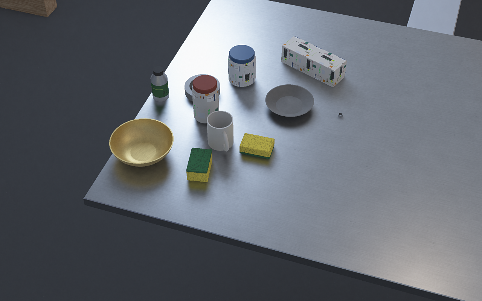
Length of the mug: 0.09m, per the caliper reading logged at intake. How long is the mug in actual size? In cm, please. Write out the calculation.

True size ~ 9.0 cm (given)
No estimate is needed, so the answer is 9.0 cm.
